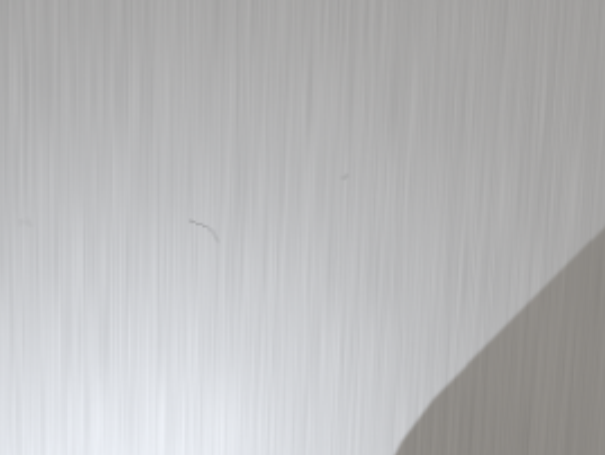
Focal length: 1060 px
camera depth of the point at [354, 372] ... 15.6 cm.
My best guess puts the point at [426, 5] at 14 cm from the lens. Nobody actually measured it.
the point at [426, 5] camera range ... 15.1 cm.
